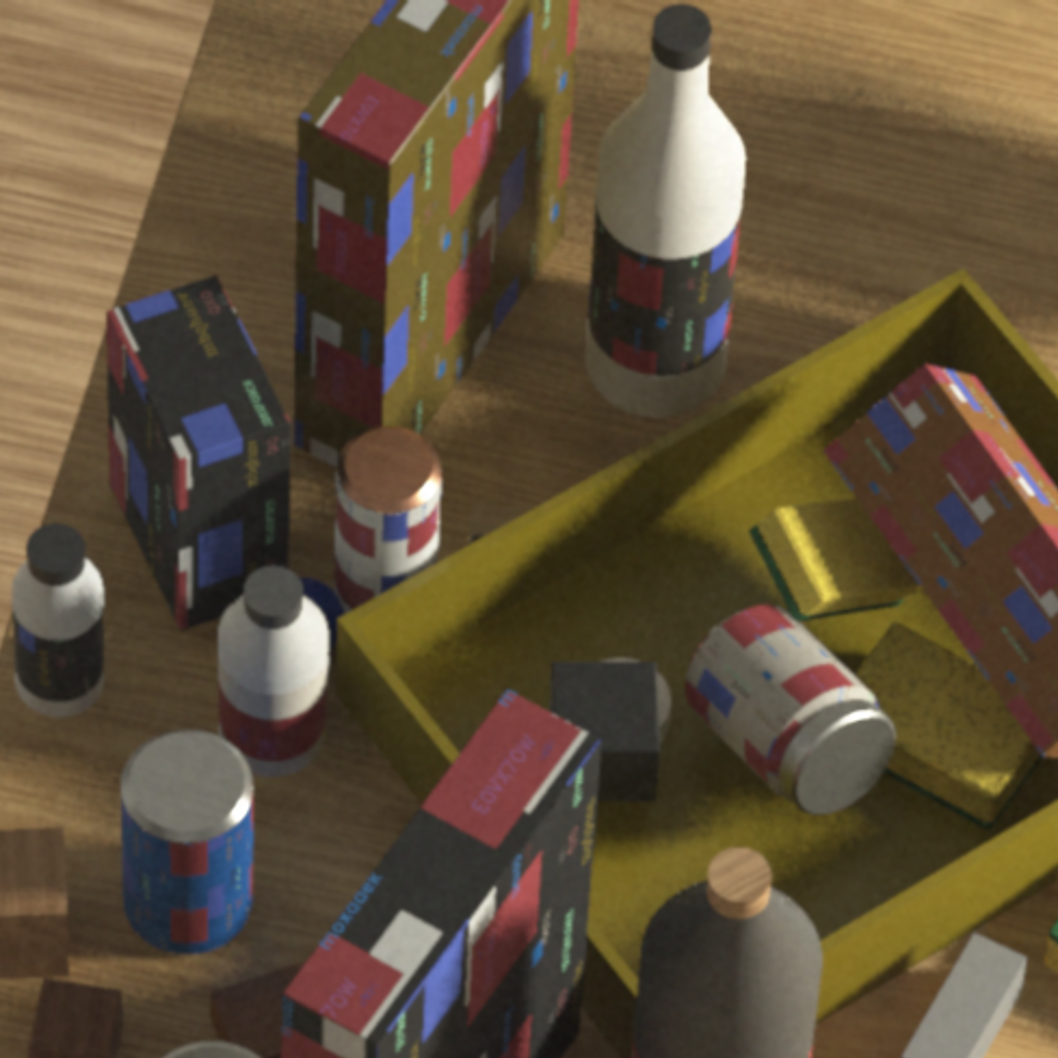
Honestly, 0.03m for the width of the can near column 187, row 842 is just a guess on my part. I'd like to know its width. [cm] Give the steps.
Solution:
Distance ≈ 425.7 cm
Opposite edges: (122, 842), (252, 842)
Apparent span = 252 - 122 = 130 px
Focal length ≈ 8470 px
Physical span = distance * apparent span / focal length = 425.7 * 130 / 8470 = 6.5 cm
